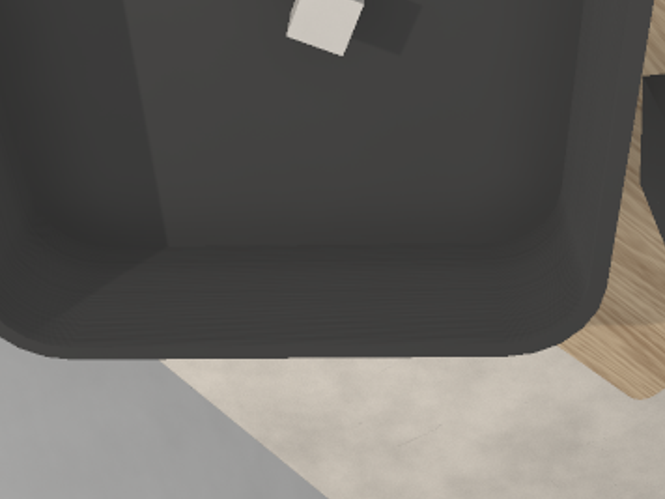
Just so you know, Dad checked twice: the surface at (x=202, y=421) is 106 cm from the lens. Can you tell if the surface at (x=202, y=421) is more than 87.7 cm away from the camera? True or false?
True.
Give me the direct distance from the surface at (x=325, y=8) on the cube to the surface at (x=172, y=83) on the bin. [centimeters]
9.1 cm.
